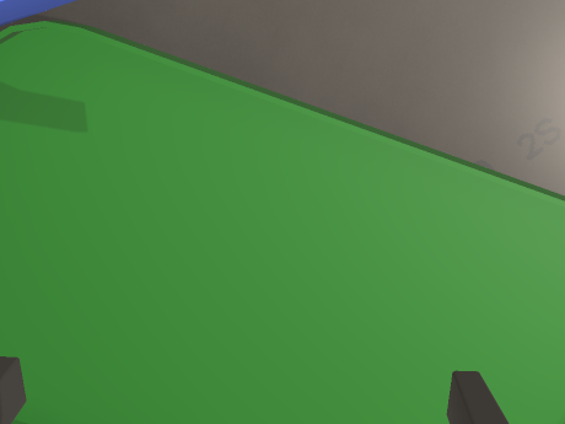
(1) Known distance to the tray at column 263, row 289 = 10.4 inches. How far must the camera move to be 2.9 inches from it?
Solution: That comes to 7.5 inches.
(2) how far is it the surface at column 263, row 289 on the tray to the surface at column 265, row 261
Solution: 0.5 inches
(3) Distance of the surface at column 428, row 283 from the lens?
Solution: 10.2 inches from the camera.
